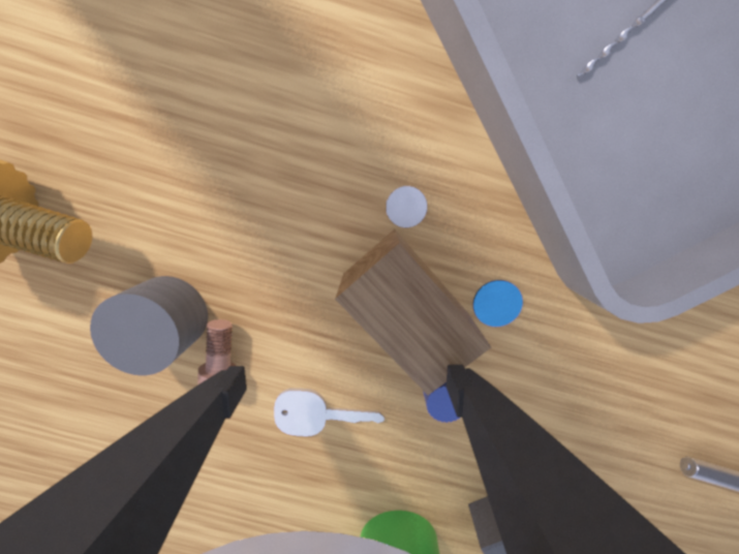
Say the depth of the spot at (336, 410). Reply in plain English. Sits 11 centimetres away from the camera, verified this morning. That's 11 centimetres.
